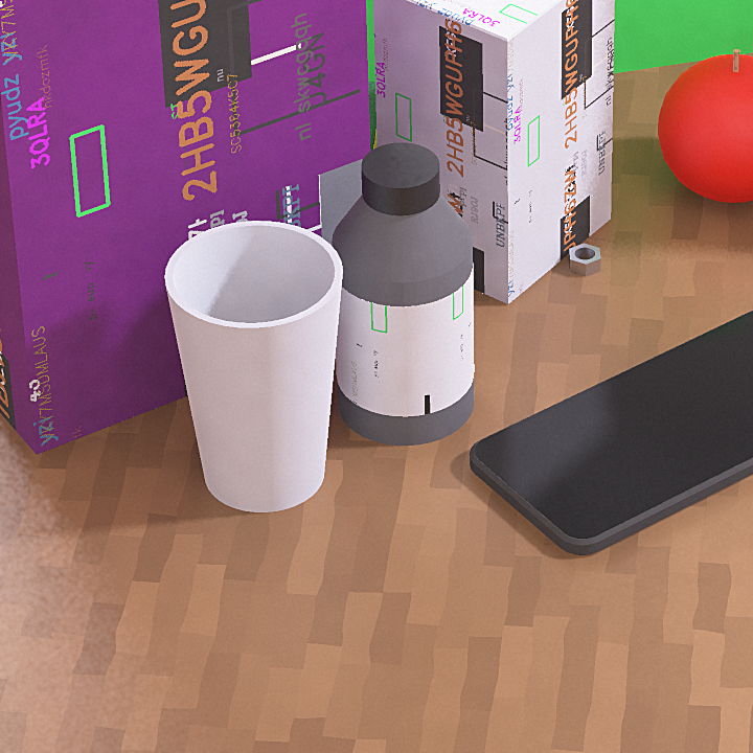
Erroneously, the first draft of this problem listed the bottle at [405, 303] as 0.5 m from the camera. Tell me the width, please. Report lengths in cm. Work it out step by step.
Depth ~ 153.2 cm
Opposite edges: (341, 295), (473, 292)
Span in the image = sqrt((473 - 341)**2 + (295 - 292)**2) = 132 px
Focal length ~ 3950 px
Physical span = depth * span in the image / focal length = 153.2 * 132 / 3950 = 5.1 cm
